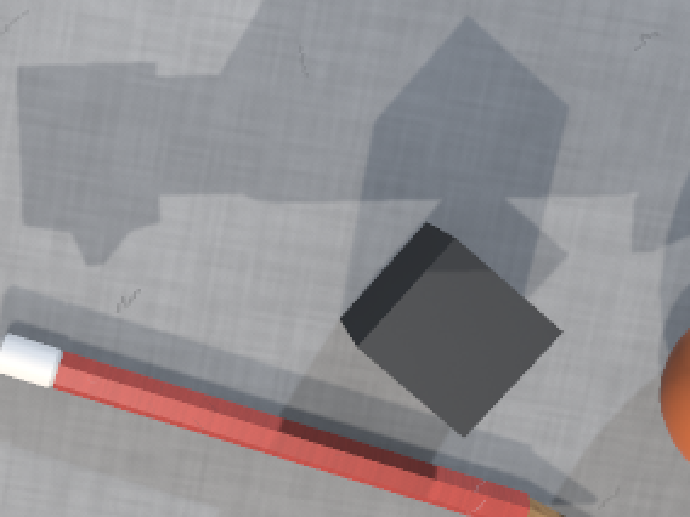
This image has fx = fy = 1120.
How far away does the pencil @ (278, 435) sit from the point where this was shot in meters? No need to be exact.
0.24 m

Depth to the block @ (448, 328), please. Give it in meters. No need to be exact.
0.22 m

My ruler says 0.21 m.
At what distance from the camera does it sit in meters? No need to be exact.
0.21 m

